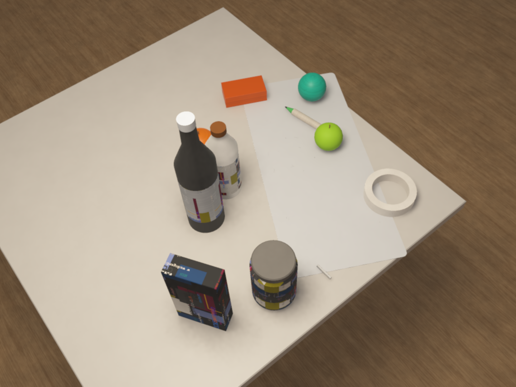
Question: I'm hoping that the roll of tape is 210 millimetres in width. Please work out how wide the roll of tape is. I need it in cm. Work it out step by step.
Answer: Distance from the camera ~ 110.8 cm
Endpoints: (365, 184), (414, 200)
Apparent size = sqrt((414 - 365)**2 + (200 - 184)**2) = 52 px
Focal length ~ 540 px
Real size = distance from the camera * apparent size / focal length = 110.8 * 52 / 540 = 10.7 cm
